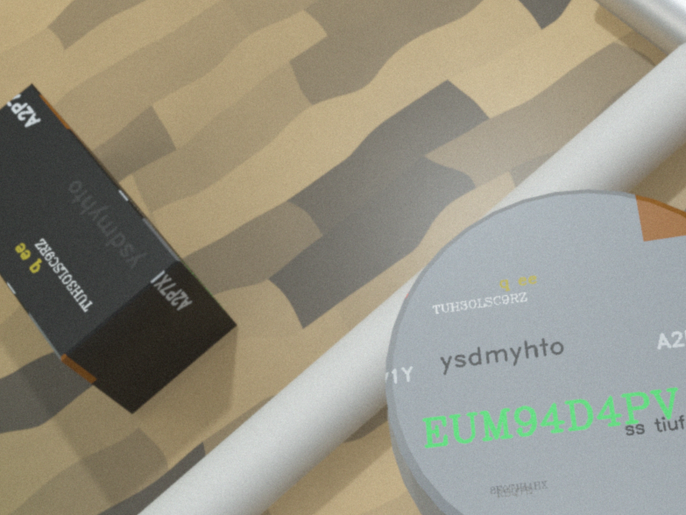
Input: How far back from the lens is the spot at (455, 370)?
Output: 24.8 cm
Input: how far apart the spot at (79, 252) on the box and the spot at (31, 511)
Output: 9.4 cm
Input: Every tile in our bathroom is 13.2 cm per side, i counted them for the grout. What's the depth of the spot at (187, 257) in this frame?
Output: 43.2 cm
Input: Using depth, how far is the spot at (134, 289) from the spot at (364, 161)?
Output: 10.6 cm
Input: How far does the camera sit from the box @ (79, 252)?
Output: 37.8 cm
